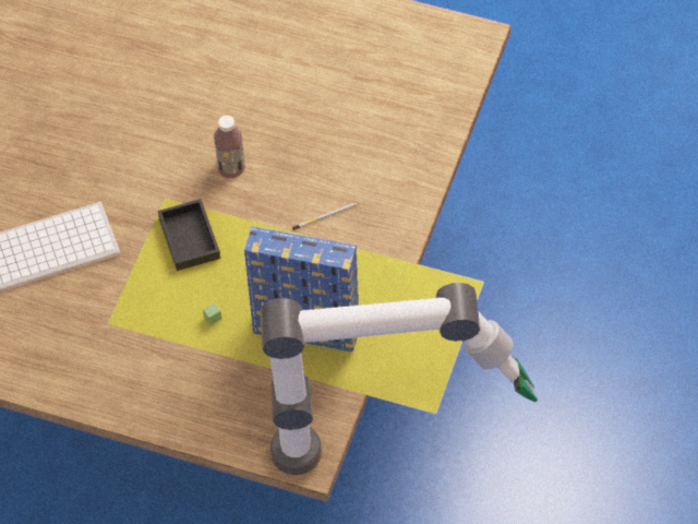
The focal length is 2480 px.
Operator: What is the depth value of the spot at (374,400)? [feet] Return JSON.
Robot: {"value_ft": 18}
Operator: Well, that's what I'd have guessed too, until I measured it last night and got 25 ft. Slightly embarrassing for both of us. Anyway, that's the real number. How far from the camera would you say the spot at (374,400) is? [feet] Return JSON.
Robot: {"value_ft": 25}
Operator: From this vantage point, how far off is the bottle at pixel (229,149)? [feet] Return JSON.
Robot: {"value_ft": 23}
